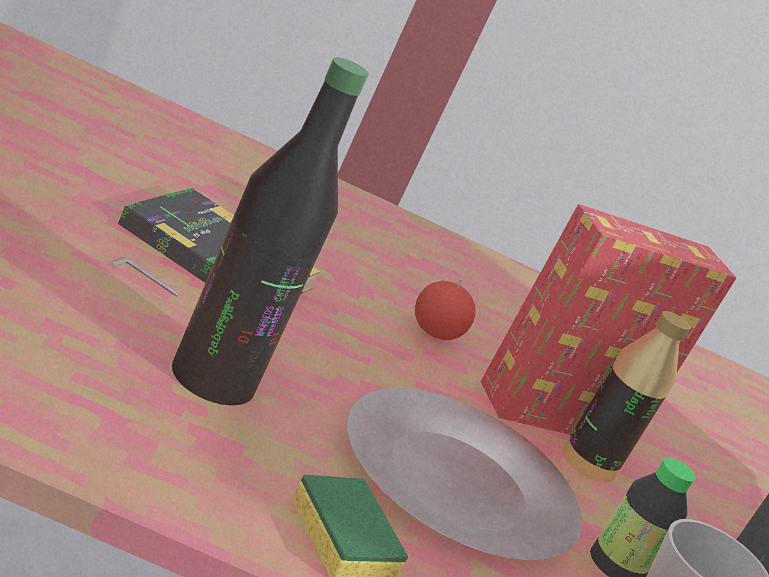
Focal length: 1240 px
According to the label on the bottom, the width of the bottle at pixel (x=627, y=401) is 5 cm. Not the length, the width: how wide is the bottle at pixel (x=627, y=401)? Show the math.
Real size = 5.0 cm (as stated)
There's nothing to calculate: the width is 5.0 cm.
